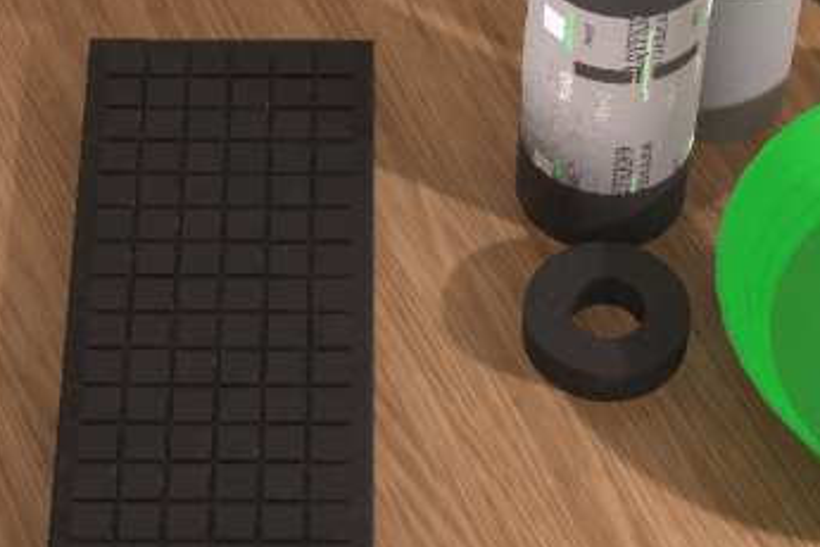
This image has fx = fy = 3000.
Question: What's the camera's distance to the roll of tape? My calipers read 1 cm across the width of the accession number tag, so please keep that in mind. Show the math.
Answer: Real size ≈ 7.0 cm
Edge pixels: (524, 322), (690, 322)
Size in pixels = 690 − 524 = 166 px
Distance from the camera = focal length × real size ÷ size in pixels = 3000 × 7.0 ÷ 166 = 126.5 cm
